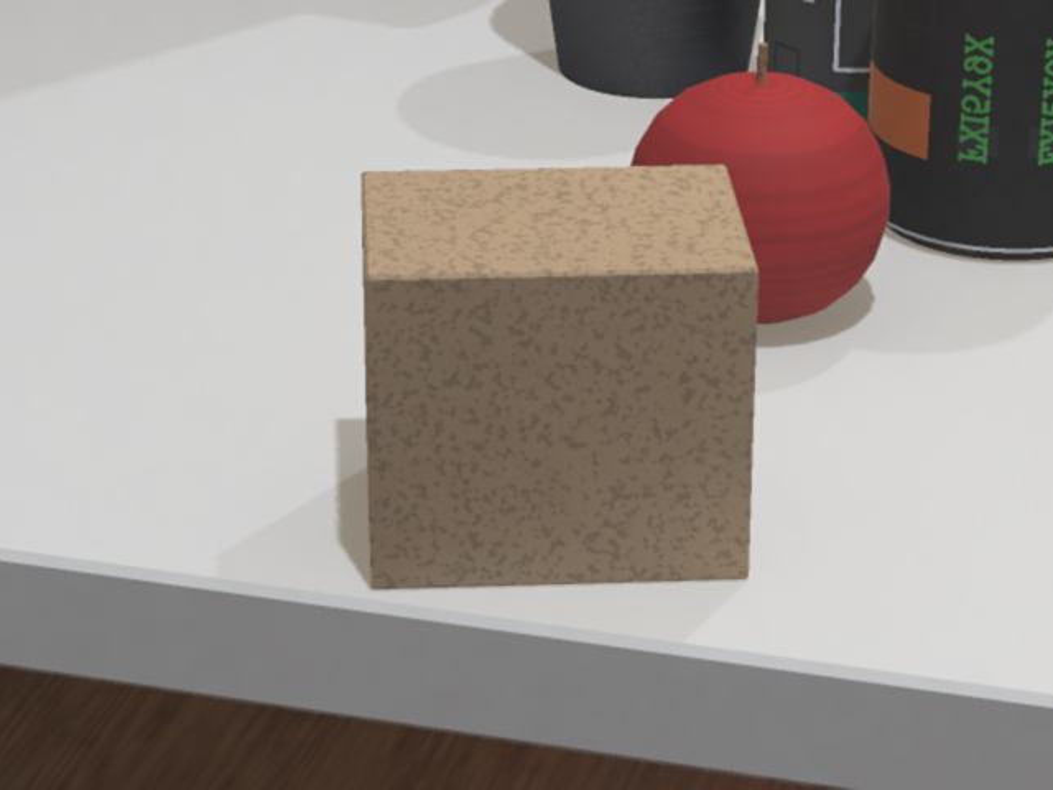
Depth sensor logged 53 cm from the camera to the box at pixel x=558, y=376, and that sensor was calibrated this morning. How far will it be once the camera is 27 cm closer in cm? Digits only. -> 26
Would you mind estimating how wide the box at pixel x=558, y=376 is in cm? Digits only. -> 6.1
